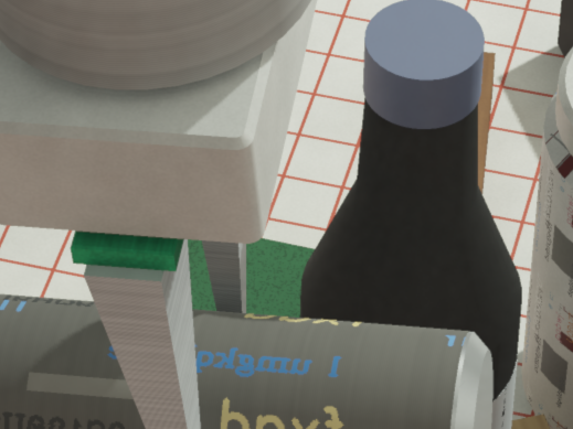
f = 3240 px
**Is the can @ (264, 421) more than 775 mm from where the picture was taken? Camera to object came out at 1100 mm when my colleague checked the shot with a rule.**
Yes.

